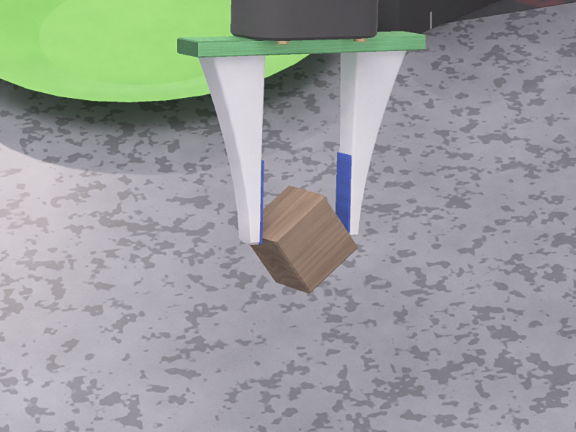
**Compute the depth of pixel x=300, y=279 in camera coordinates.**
918 mm

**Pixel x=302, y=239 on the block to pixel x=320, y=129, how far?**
353 mm

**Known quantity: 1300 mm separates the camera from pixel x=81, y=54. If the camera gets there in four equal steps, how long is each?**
325 mm

